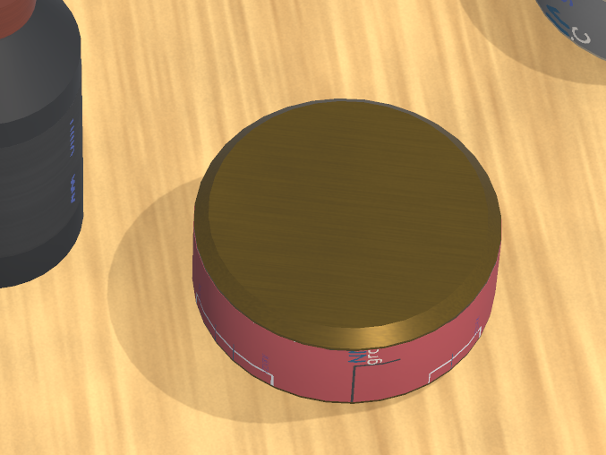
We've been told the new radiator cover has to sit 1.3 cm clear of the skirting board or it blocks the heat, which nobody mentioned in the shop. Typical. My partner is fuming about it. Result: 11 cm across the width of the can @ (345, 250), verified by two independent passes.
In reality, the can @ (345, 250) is 11 cm wide.
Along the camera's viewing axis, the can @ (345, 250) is 154.2 cm out.
